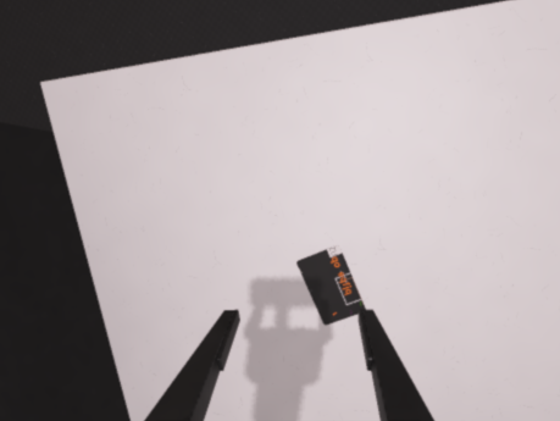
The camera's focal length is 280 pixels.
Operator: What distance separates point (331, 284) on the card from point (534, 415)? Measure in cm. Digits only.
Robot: 29
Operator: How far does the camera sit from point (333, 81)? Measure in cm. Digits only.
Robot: 29.4
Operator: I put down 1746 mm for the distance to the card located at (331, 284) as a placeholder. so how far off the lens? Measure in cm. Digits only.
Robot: 30.9
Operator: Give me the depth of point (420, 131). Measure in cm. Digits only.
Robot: 27.7
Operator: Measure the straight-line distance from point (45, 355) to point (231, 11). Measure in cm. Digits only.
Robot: 117.4
